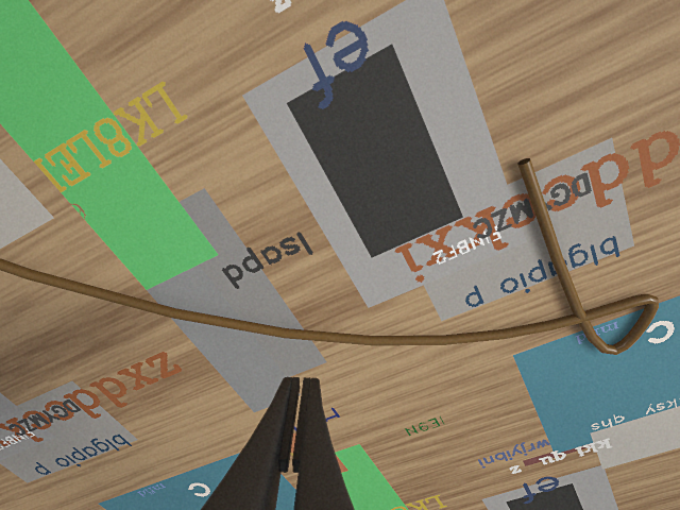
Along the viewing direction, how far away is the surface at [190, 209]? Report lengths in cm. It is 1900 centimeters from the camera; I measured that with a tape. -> 1900 centimeters can't be right. It looks like about 15.5 centimeters.
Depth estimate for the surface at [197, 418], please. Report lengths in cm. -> 20.7 centimeters
